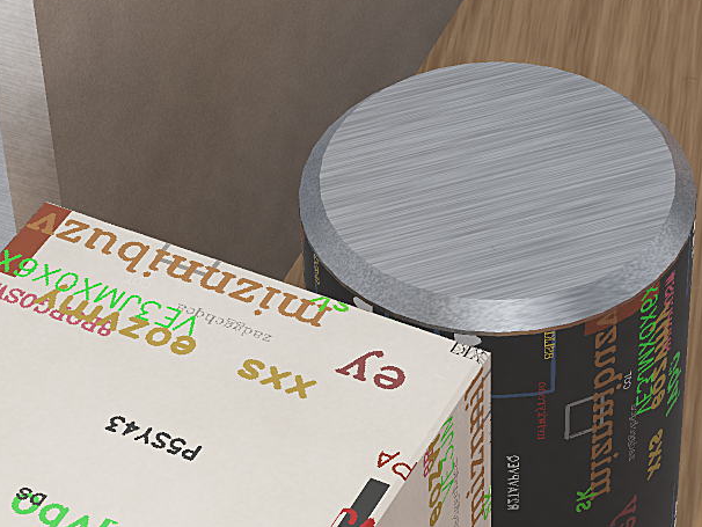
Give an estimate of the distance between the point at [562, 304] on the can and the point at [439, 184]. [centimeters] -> 3.7 centimeters
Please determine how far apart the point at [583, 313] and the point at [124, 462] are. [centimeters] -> 14.3 centimeters
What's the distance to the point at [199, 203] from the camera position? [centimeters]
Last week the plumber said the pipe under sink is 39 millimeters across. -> 60.8 centimeters
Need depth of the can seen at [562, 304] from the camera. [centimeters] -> 50.7 centimeters
